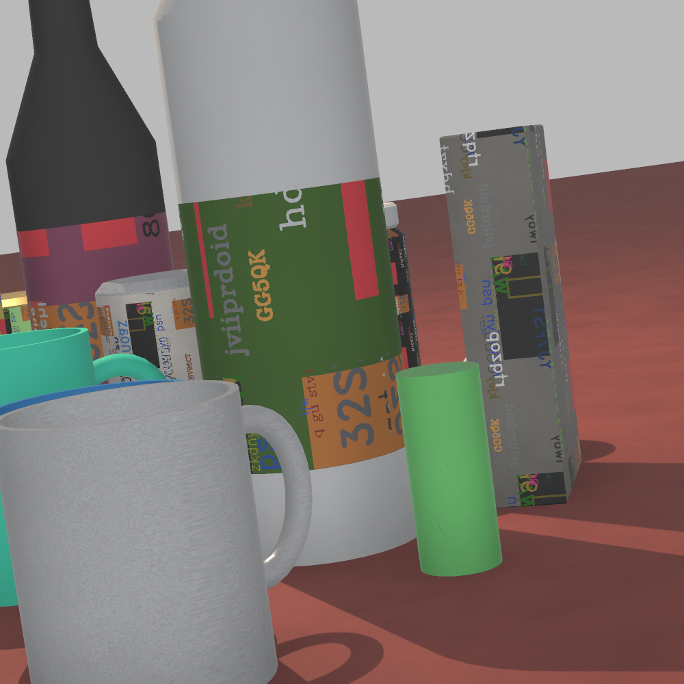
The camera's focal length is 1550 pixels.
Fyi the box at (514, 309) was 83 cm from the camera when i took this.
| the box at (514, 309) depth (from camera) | 83 cm |
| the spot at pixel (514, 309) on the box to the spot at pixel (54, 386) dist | 25 cm |
